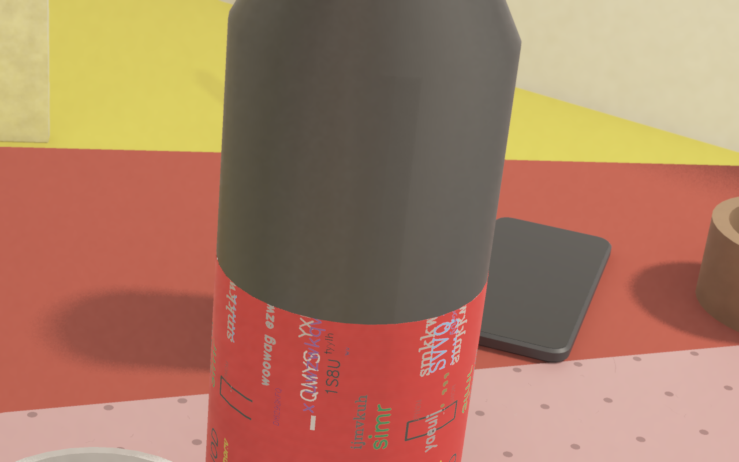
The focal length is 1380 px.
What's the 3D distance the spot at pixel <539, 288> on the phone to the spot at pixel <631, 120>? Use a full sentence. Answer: In the real scene, the spot at pixel <539, 288> on the phone and the spot at pixel <631, 120> are separated by 3105 mm, point to point.
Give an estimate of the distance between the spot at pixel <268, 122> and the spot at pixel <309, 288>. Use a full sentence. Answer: Measured in 3D, the distance from the spot at pixel <268, 122> to the spot at pixel <309, 288> is 51 mm.
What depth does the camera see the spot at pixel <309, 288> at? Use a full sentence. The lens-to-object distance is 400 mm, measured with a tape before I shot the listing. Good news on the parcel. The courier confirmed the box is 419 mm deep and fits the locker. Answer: The spot at pixel <309, 288> sits 400 mm from the camera.
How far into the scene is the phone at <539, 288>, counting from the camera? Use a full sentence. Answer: The z-distance from the camera to the phone at <539, 288> is 753 mm.
